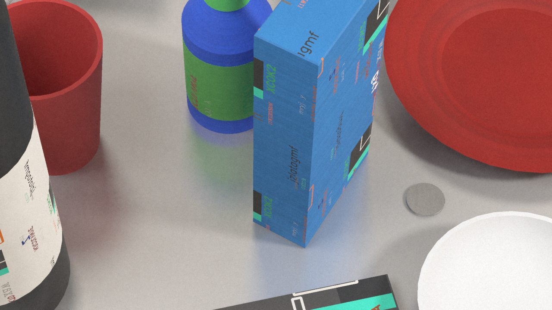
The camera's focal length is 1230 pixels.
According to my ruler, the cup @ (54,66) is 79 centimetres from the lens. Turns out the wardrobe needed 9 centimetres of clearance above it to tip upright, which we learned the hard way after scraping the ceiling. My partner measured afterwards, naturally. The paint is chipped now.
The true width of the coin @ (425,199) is 2.5 centimetres.
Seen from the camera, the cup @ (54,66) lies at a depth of 79 centimetres.
